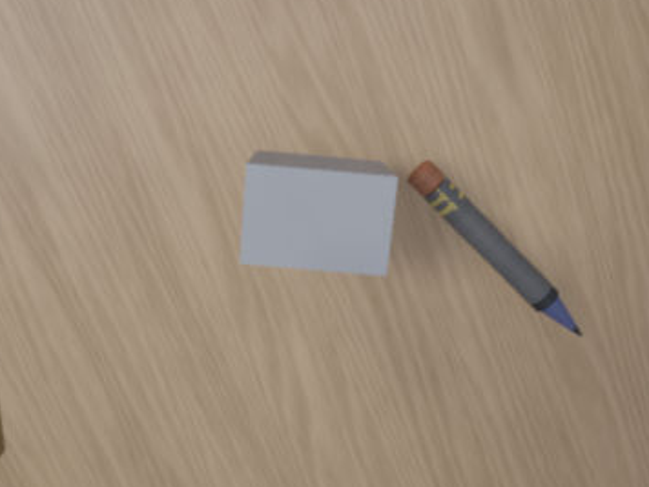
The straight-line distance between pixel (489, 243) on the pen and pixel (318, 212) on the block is 71 millimeters.
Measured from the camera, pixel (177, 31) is 240 millimeters away.
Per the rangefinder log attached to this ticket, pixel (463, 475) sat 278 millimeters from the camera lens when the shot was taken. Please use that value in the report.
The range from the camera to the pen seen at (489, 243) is 247 millimeters.
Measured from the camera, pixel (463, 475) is 278 millimeters away.
